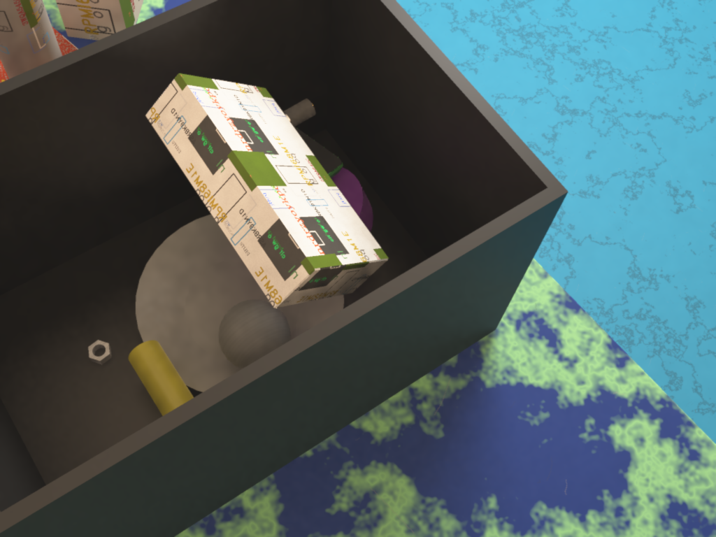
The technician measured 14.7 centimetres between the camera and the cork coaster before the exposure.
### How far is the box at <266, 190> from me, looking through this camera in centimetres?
53 centimetres

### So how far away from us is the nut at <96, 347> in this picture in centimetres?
69.5 centimetres

